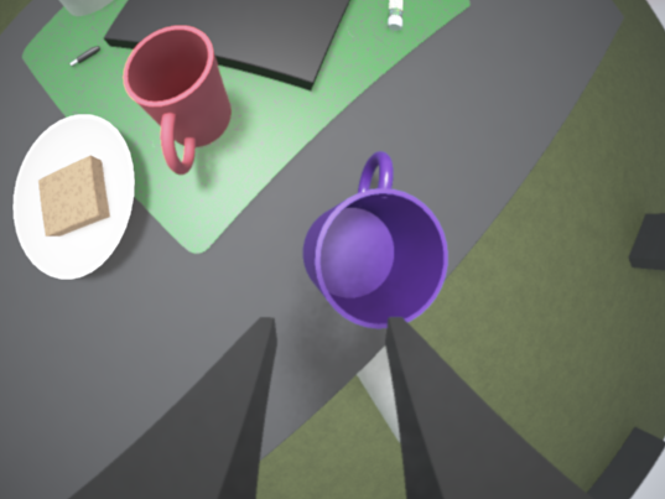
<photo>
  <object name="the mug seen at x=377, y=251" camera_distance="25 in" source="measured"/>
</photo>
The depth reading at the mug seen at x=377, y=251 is 25 in.
